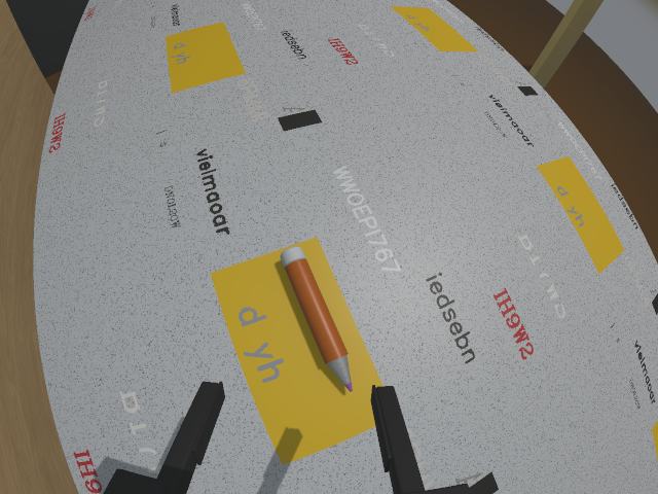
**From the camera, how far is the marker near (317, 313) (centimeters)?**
About 21.8 cm.

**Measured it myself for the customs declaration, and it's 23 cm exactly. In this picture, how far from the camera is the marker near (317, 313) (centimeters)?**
23 cm.

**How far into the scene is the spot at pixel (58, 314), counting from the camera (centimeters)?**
About 21.5 cm.

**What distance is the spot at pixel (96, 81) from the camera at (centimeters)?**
About 33.2 cm.

